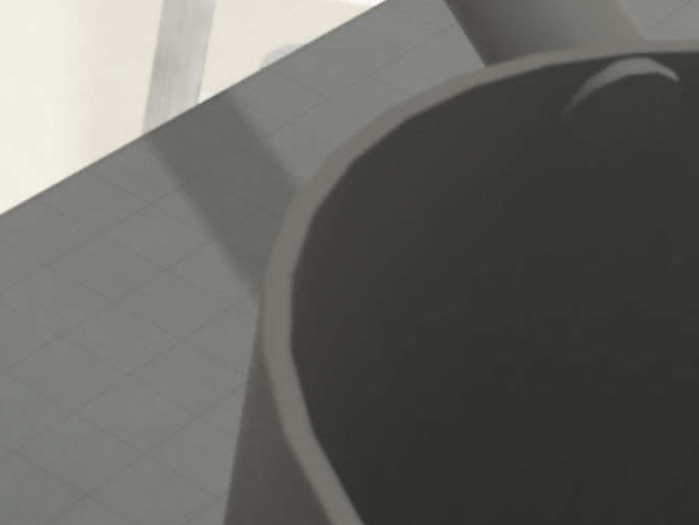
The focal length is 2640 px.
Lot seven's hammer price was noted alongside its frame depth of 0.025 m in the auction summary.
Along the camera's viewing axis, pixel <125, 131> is 2.26 m out.
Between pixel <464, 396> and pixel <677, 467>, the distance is 0.04 m.
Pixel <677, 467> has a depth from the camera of 0.41 m.
